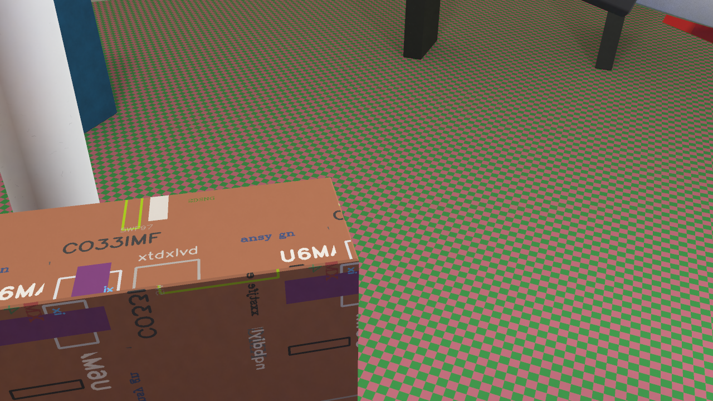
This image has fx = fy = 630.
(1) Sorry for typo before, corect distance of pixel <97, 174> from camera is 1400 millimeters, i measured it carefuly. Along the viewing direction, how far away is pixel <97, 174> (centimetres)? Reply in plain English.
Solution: 140 cm.
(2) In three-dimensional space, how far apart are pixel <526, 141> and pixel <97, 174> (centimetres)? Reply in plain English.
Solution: Straight line: 100.8 cm.
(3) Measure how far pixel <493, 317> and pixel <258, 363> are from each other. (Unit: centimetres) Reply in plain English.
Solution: It comes to 90.1 cm.
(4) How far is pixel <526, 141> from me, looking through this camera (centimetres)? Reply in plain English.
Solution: Depth: 153.7 cm.
